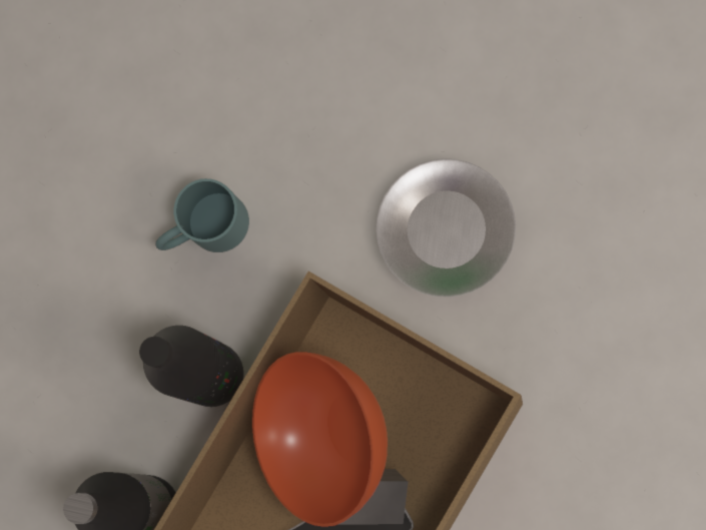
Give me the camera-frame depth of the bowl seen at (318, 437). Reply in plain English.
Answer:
Roughly 1.89 metres.
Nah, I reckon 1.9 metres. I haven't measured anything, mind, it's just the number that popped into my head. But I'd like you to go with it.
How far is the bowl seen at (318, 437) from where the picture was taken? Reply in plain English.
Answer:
Somewhere near 1.89 metres.
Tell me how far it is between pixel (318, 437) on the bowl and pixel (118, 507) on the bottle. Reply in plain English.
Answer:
Around 0.24 metres, point to point.
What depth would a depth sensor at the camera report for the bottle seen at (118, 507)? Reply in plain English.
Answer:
Depth: 1.78 metres.
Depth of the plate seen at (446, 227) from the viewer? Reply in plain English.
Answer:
2 metres from the camera.
